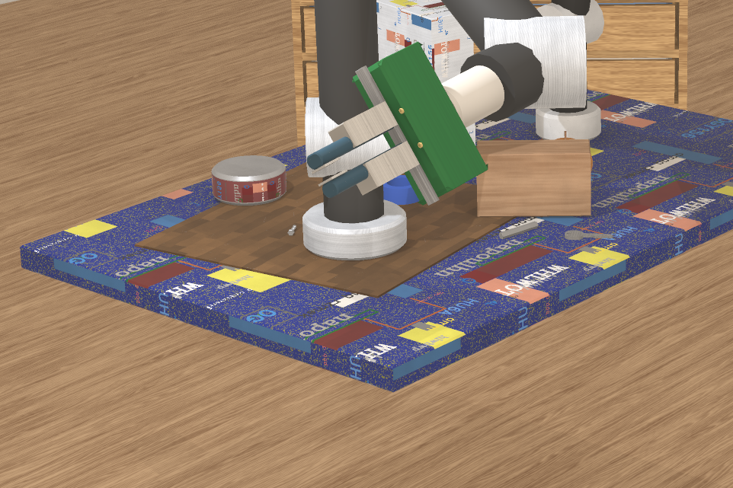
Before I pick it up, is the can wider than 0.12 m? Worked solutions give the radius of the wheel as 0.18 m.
No

